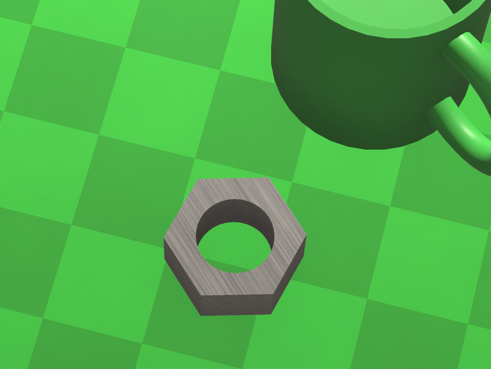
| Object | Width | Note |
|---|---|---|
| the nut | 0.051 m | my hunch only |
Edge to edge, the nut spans 0.044 m.
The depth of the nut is 0.662 m.
